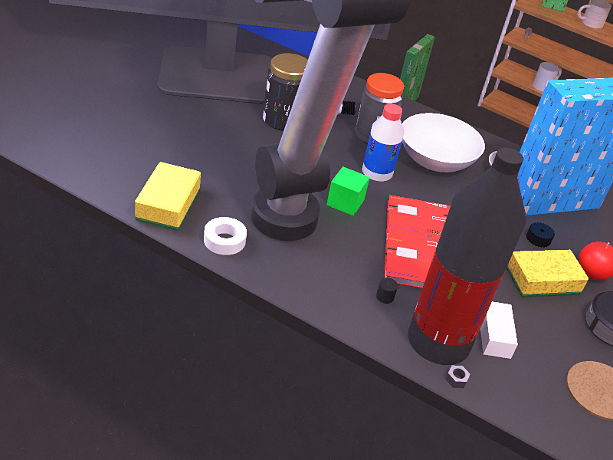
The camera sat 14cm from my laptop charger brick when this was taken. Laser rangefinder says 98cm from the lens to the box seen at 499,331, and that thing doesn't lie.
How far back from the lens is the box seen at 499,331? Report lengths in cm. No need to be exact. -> 98cm.
